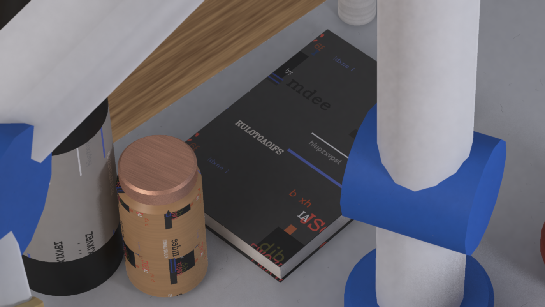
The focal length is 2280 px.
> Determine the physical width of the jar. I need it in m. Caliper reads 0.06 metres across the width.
0.06
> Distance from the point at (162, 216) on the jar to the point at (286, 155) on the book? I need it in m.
0.17
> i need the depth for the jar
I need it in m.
1.59
